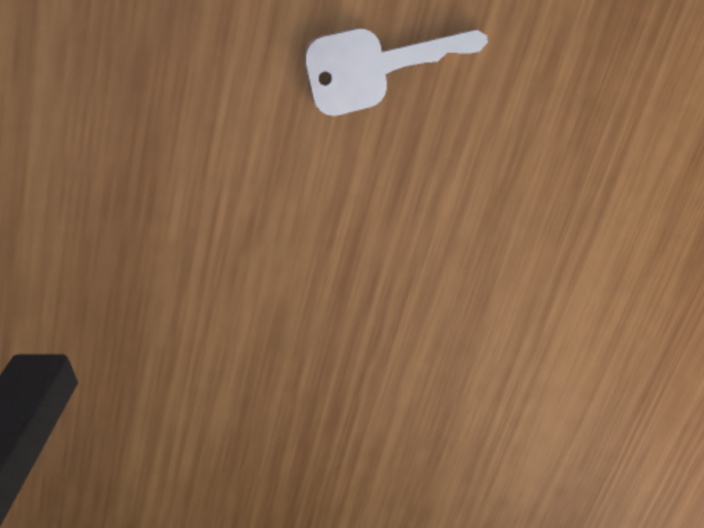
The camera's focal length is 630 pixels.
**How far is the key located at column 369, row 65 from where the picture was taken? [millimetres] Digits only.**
183

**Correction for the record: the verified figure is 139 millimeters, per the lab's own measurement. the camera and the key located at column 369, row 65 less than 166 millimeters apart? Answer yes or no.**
yes

